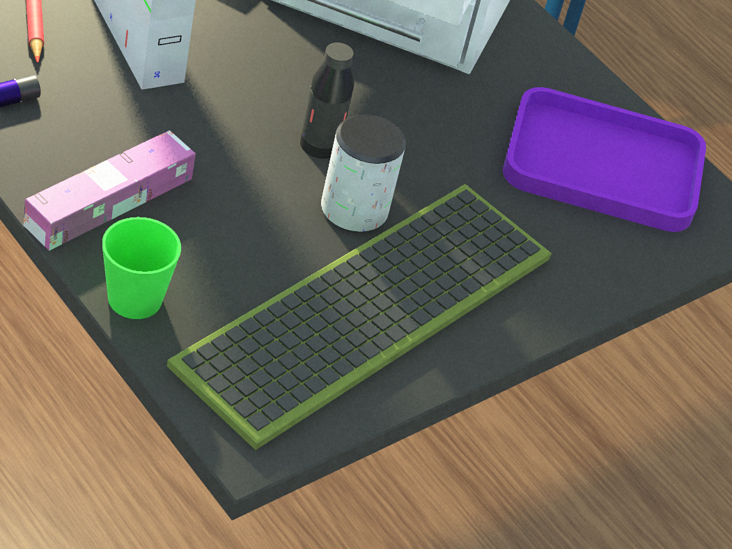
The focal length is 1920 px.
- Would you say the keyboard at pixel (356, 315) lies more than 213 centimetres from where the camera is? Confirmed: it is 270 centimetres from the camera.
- yep
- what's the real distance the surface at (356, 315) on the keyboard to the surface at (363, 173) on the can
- approx. 21 centimetres
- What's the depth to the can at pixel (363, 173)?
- approx. 276 centimetres
